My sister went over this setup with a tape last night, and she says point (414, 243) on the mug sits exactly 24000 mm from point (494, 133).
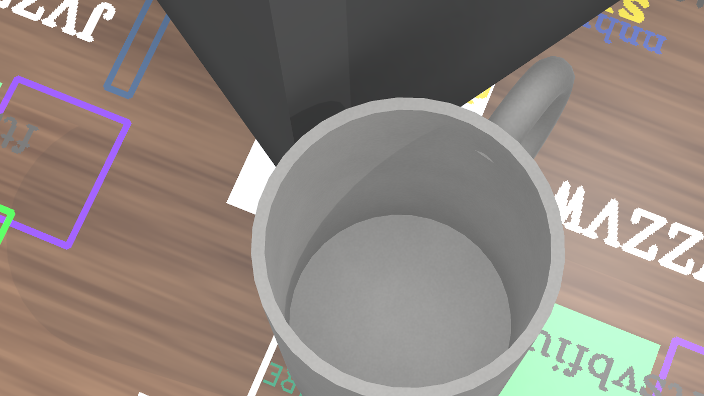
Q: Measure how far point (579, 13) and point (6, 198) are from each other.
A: 179 mm.
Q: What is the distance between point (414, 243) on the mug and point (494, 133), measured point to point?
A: It looks closer to 91 mm, so I'd double-check that 24000 mm.
